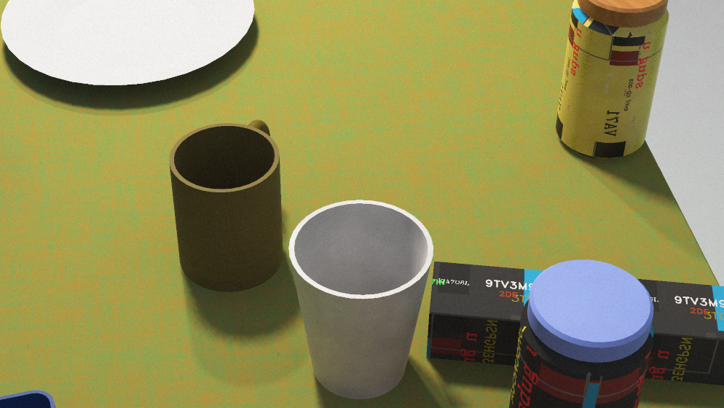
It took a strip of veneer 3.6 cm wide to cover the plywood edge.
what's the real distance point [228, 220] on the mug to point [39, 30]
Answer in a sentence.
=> Measured in 3D, the distance from point [228, 220] on the mug to point [39, 30] is 34.8 cm.
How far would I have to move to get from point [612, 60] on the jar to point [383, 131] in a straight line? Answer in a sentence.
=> In the real scene, point [612, 60] on the jar and point [383, 131] are separated by 18.4 cm, point to point.
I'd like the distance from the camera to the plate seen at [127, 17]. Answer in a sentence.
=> The depth of the plate seen at [127, 17] is 108.3 cm.
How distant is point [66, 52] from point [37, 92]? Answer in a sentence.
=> Going straight from point [37, 92] to point [66, 52] covers 5.1 cm.
